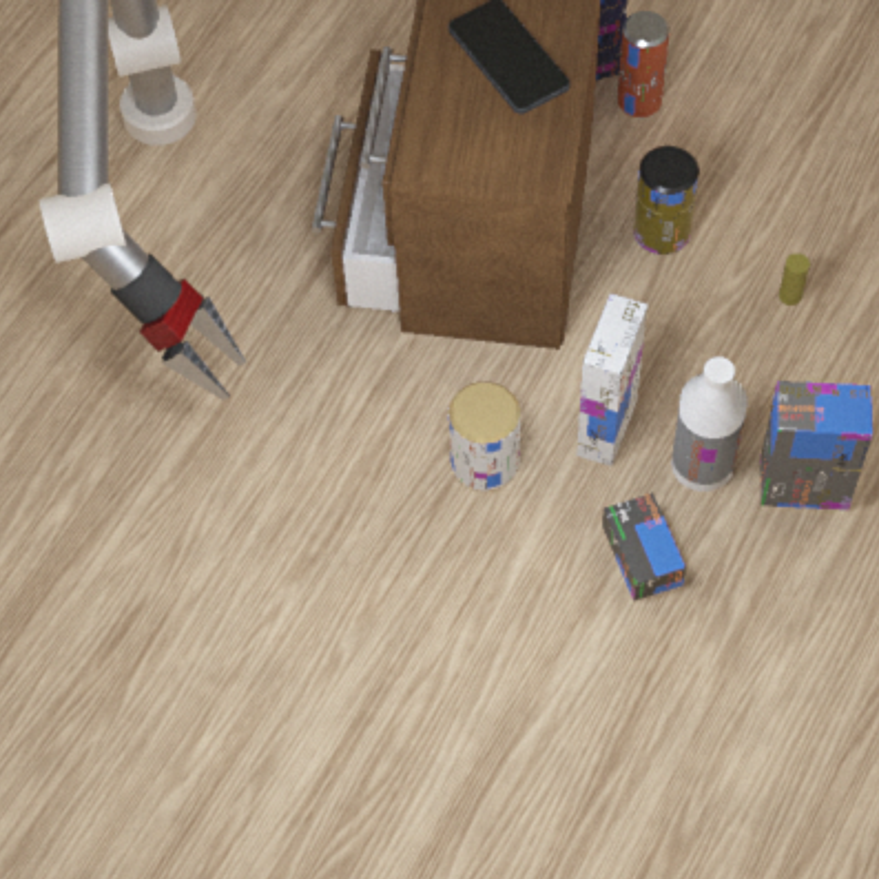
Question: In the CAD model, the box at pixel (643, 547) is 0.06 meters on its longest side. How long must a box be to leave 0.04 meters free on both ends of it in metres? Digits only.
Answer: 0.14

